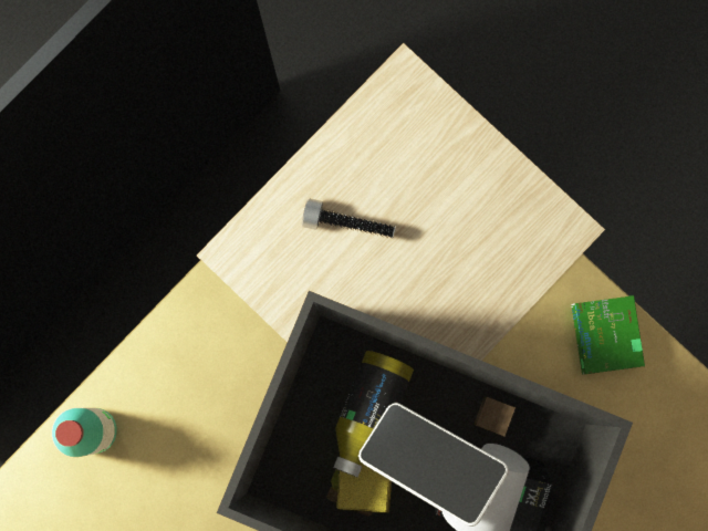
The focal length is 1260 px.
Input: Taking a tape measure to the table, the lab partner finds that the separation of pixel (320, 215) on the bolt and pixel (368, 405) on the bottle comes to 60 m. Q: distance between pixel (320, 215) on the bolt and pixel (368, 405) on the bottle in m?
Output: About 0.27 m, going by the photo. Is 60 m a typo?
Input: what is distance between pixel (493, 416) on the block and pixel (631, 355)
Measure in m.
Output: approx. 0.19 m
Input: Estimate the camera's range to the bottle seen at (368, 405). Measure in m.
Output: approx. 1.43 m
